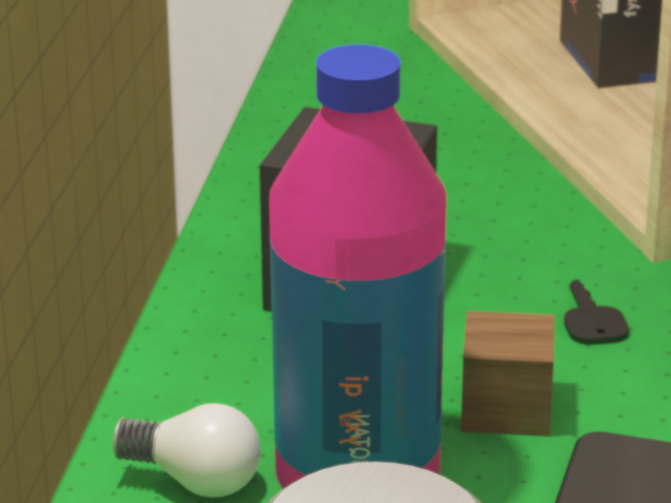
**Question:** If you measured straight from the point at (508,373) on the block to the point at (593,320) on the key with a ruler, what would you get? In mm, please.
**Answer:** Just about 97 millimeters.

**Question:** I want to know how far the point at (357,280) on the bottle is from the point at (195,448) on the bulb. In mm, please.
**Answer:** Looks like 98 millimeters.

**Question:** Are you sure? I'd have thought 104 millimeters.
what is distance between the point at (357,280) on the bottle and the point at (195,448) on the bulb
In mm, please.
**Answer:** approx 98 millimeters

